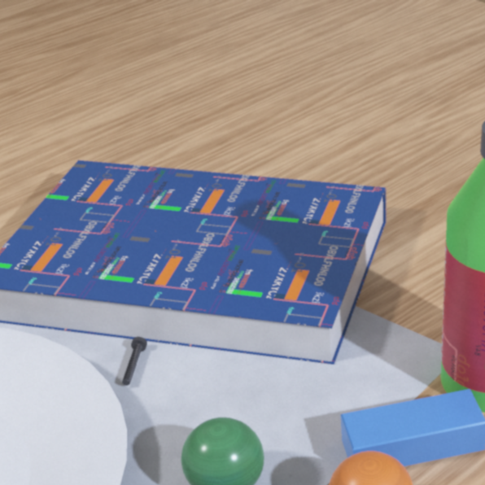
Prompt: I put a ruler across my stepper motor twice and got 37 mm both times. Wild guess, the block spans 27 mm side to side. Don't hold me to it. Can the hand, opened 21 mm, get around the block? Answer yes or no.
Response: no

